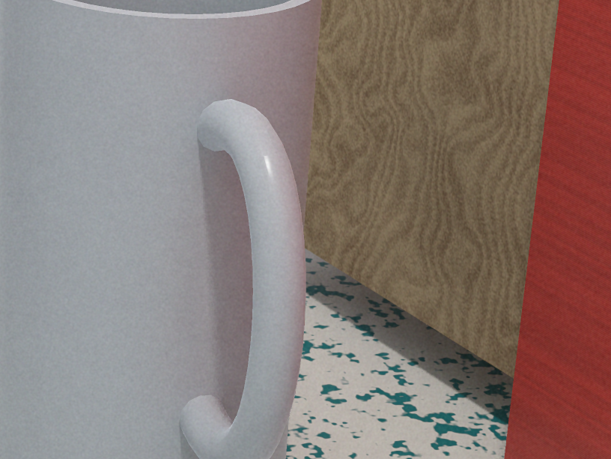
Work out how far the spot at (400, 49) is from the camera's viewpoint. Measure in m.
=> About 0.531m.
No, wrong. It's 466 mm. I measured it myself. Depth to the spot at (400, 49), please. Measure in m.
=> 0.466m.
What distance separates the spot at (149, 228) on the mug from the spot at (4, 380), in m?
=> About 0.048m.
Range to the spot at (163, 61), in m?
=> About 0.373m.
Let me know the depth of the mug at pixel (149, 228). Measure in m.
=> About 0.384m.
